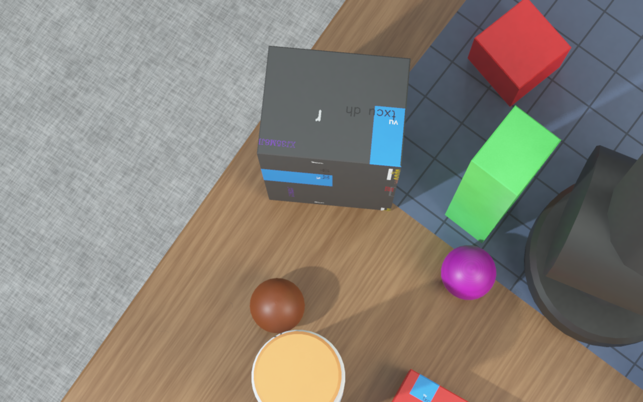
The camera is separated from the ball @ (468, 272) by 88.7 centimetres.
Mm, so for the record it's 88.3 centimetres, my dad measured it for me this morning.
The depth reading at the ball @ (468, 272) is 88.3 centimetres.
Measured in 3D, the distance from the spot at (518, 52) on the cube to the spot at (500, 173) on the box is 18.2 centimetres.
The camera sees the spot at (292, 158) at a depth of 78.7 centimetres.
